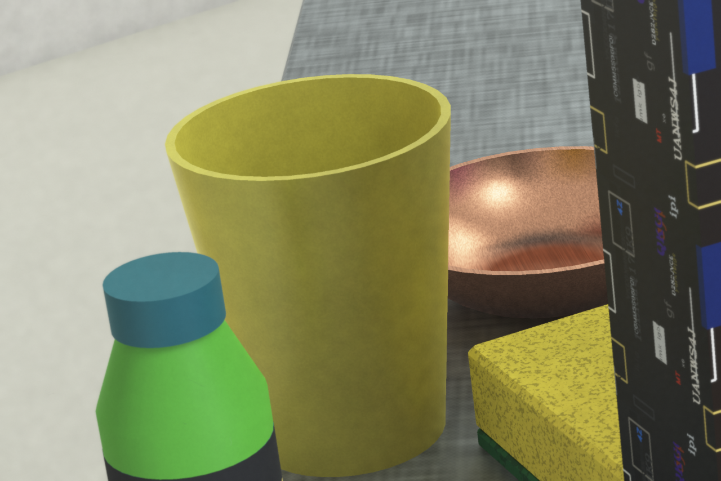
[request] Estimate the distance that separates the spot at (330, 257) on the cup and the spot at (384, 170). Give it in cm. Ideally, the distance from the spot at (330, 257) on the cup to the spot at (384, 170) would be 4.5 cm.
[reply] about 3 cm
